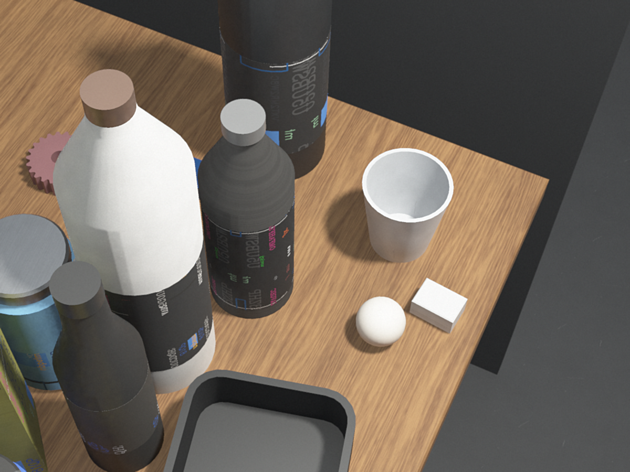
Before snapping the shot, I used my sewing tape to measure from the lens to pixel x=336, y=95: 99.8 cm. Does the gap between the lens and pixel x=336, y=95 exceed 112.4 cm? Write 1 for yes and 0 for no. 0
